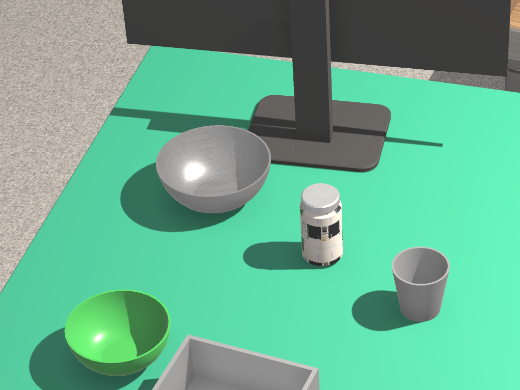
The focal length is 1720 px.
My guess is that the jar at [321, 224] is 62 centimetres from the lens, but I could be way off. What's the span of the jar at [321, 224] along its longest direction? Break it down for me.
Distance from the camera ≈ 250.1 cm
Opposite edges: (319, 183), (322, 265)
Size in the image = sqrt((322 - 319)^2 + (265 - 183)^2) = 82 px
Physical size = distance from the camera * size in the image / focal length = 250.1 * 82 / 1720 = 11.9 cm
